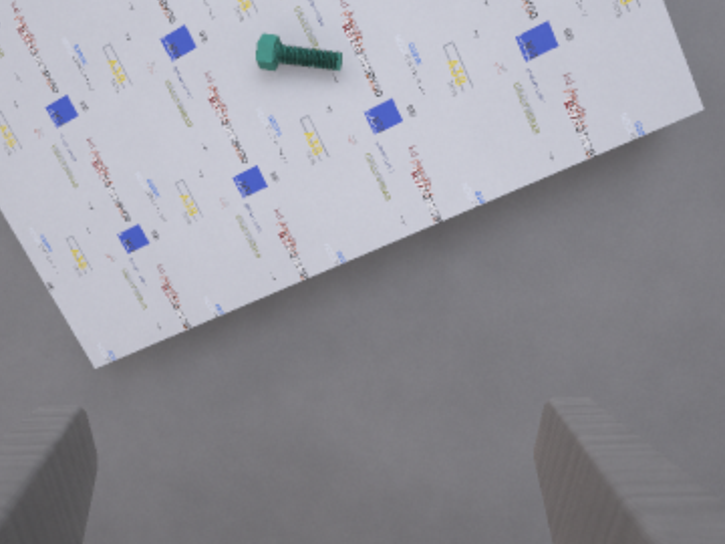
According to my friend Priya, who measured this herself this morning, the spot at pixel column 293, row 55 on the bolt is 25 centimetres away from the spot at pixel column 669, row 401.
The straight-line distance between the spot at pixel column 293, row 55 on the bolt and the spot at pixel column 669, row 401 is 25 centimetres.
